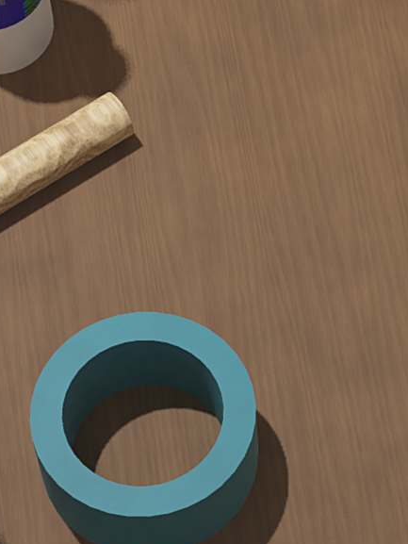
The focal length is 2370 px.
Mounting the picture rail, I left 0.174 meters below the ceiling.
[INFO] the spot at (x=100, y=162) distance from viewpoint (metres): 1.231
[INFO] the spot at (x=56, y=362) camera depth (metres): 1.122
